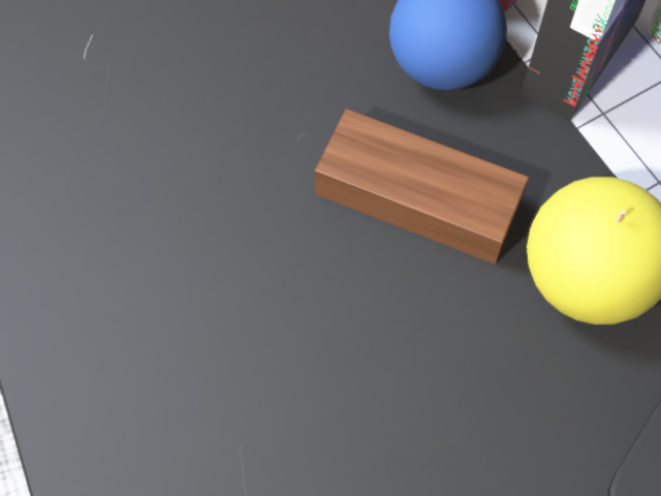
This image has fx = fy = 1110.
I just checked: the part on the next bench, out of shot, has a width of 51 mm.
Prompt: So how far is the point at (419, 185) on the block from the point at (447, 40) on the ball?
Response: approximately 81 mm

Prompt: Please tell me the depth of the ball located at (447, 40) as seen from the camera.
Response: approximately 605 mm

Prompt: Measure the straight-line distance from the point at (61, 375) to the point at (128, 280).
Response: approximately 63 mm

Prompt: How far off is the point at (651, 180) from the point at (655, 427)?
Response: approximately 148 mm

